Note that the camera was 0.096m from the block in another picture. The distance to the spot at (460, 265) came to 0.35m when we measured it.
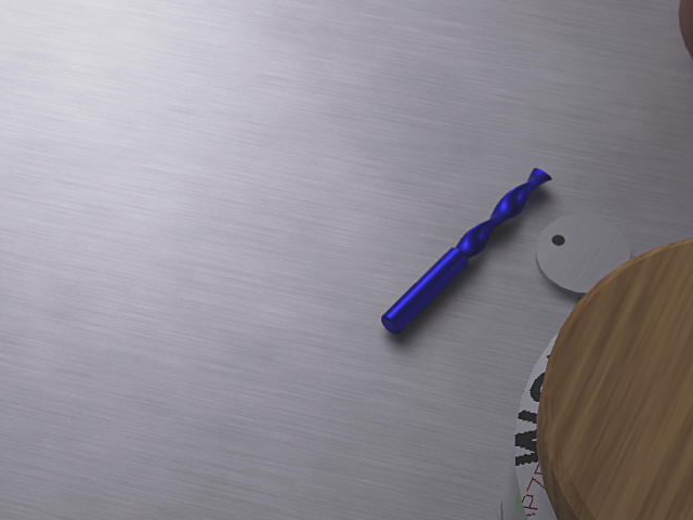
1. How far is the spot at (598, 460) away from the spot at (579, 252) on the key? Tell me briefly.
It comes to 0.147m.
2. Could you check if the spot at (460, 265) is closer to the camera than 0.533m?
yes
